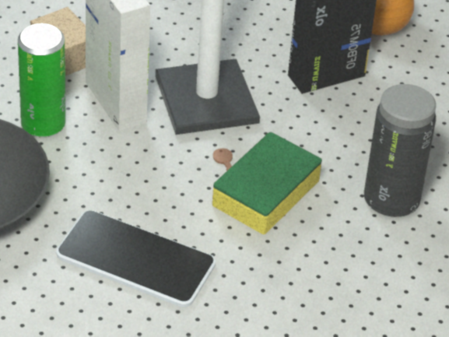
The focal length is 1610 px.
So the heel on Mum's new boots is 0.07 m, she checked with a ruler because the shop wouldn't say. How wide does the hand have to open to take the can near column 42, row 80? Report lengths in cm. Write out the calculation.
Distance ~ 182.7 cm
Endpoints: (19, 81), (65, 80)
Size in the image = sqrt((65 - 19)**2 + (81 - 80)**2) = 46 px
Real size = distance * size in the image / focal length = 182.7 * 46 / 1610 = 5.2 cm
